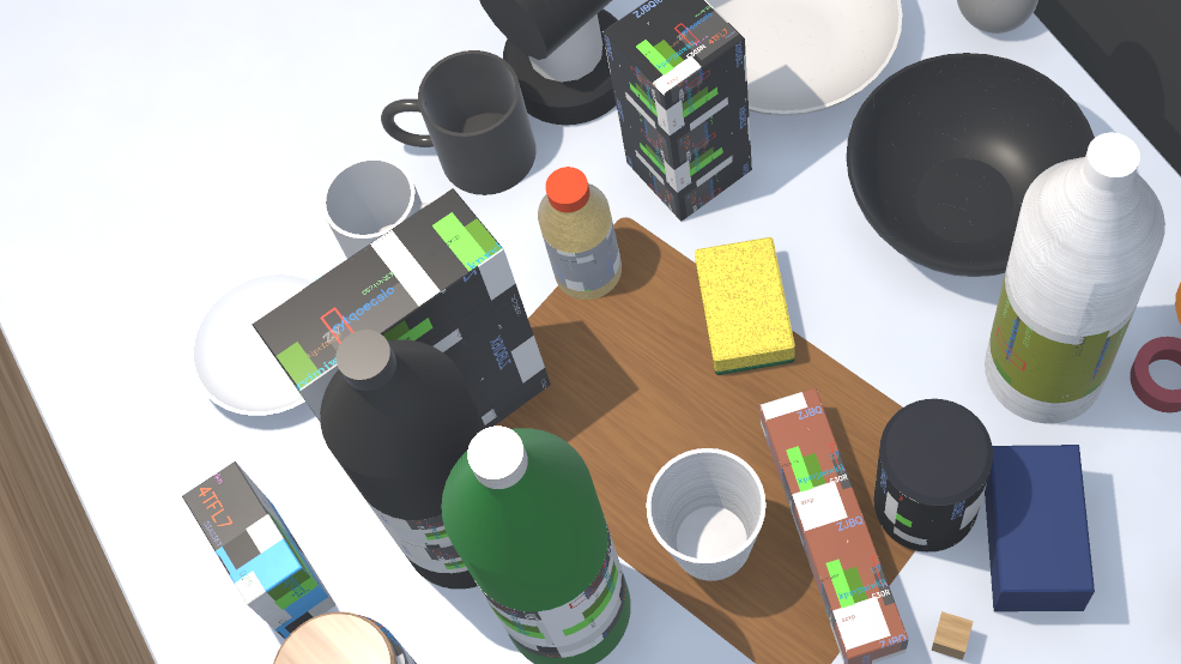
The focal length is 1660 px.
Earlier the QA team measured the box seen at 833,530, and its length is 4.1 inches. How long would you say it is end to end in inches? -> 4.1 inches
